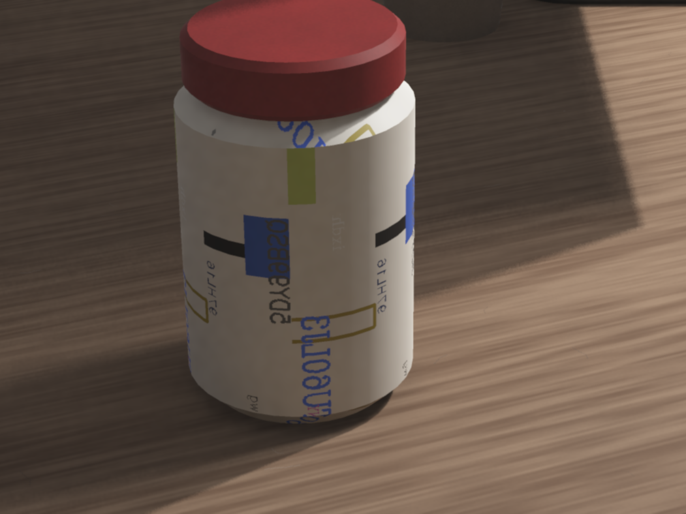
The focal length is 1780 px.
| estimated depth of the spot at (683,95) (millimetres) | 659 |
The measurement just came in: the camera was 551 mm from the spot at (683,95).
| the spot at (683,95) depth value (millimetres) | 551 |
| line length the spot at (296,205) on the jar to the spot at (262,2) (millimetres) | 49 |
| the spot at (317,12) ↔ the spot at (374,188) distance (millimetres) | 41 |
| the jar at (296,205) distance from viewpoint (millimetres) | 358 |
